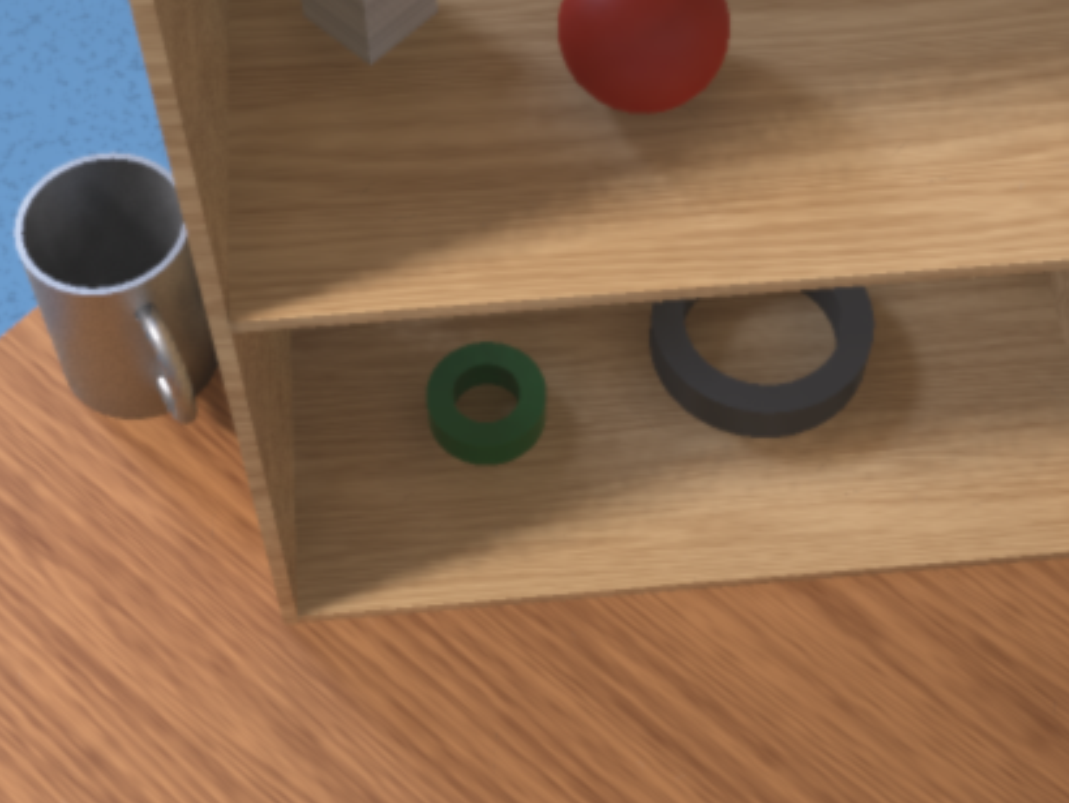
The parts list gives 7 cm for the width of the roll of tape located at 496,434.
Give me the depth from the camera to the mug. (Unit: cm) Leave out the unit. 114.7
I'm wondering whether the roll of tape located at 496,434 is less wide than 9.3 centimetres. yes
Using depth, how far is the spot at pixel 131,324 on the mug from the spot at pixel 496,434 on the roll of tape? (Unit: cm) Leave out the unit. 22.1
